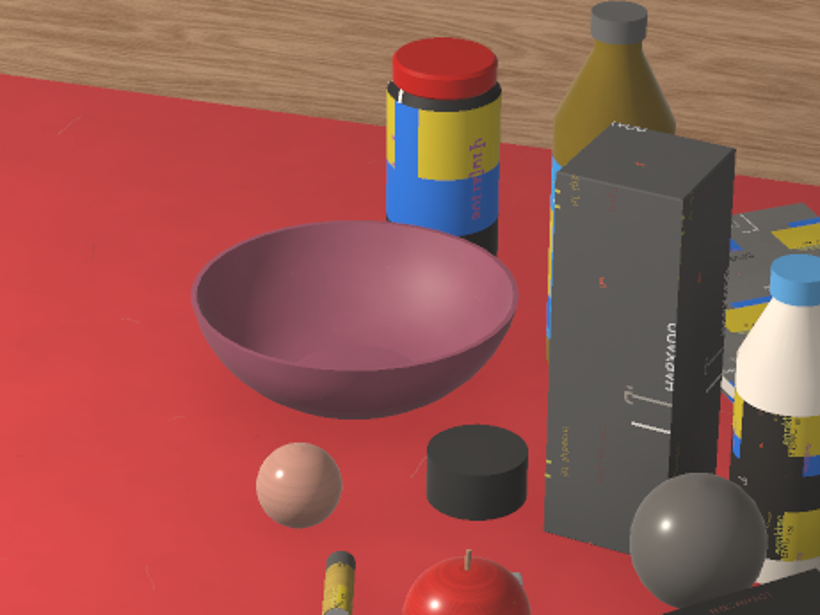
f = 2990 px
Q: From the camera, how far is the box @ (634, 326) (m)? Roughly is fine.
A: 1.4
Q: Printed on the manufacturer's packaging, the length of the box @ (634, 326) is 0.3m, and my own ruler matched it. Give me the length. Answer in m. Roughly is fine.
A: 0.3
